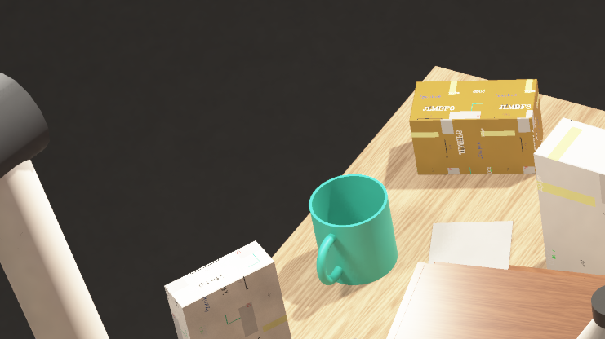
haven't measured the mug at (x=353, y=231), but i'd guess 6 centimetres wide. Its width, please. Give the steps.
Distance ≈ 247.4 cm
Opposite edges: (315, 234), (392, 225)
Span in the image = √((392 − 315)² + (234 − 225)²) = 78 px
Focal length ≈ 2350 px
Physical span = distance × span in the image / focal length = 247.4 × 78 / 2350 = 8.2 cm
